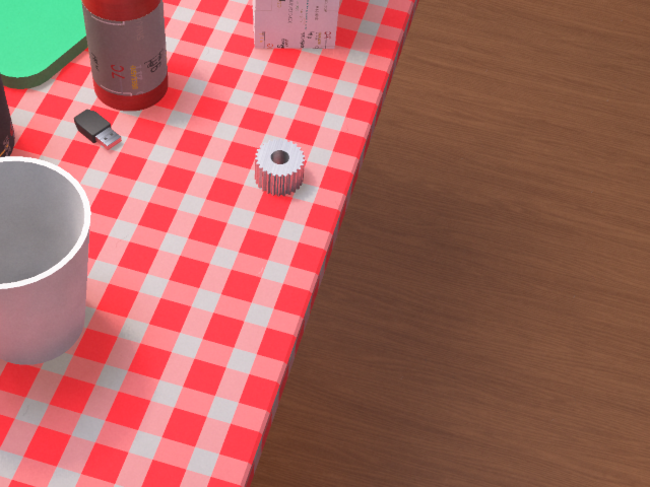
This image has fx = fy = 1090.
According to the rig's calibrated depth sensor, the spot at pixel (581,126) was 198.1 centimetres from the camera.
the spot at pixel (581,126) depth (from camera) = 198.1 centimetres.
